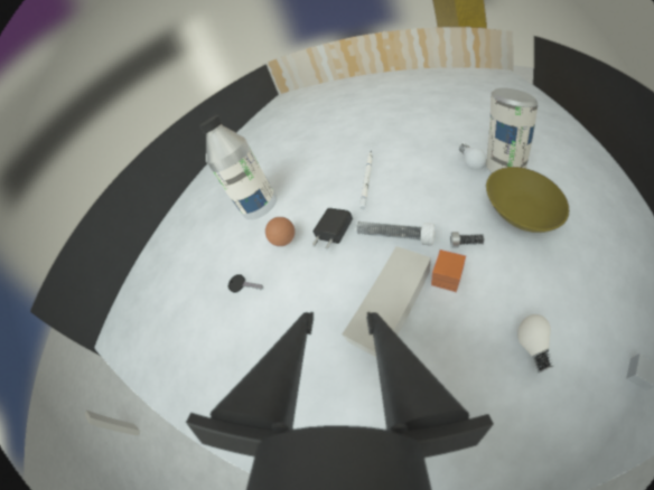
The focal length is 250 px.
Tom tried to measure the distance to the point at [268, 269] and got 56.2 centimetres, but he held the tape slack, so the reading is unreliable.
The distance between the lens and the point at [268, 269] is 30.9 centimetres.
